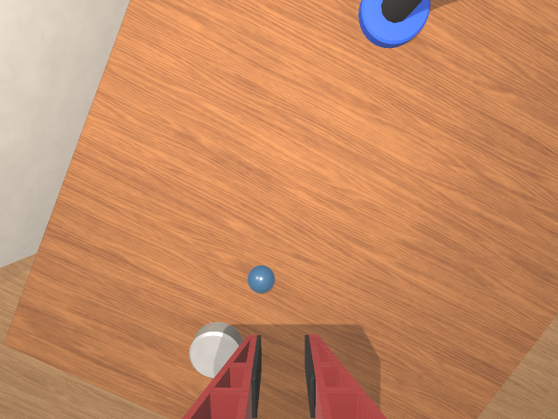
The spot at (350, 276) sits 48.8 cm from the camera.
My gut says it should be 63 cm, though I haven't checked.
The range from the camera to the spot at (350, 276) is 48.8 cm.
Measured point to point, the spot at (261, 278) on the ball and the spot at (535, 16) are 52.6 cm apart.
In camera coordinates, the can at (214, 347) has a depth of 48 cm.
